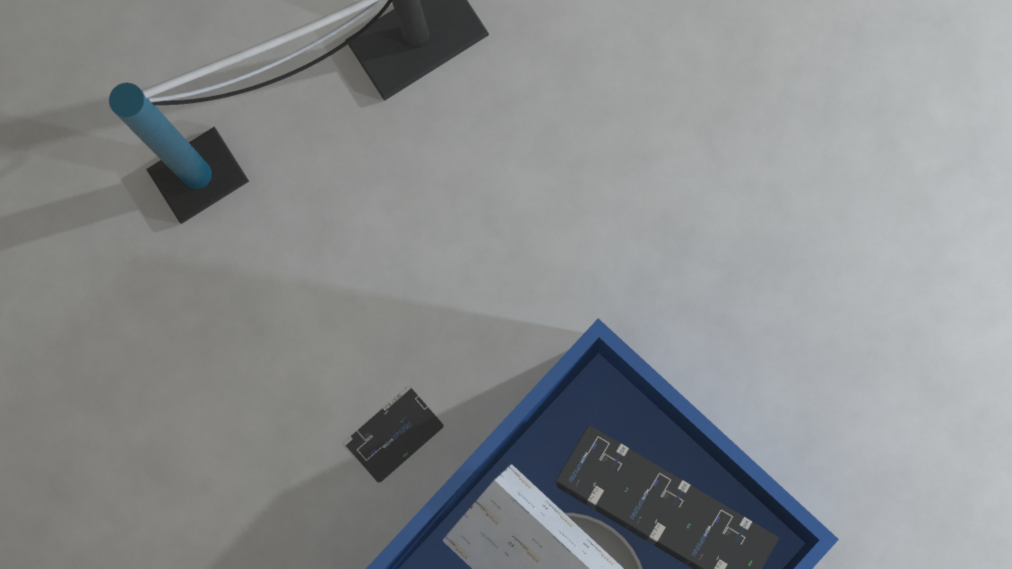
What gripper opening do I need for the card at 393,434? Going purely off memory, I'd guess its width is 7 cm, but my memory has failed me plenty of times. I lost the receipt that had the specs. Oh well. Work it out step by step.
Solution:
Distance: about 265.9 cm
Edge pixels: (376, 414), (411, 455)
Size in pixels = sqrt((411 - 376)^2 + (455 - 414)^2) = 54 px
Focal length: about 2700 px
Real size = distance * size in pixels / focal length = 265.9 * 54 / 2700 = 5.3 cm
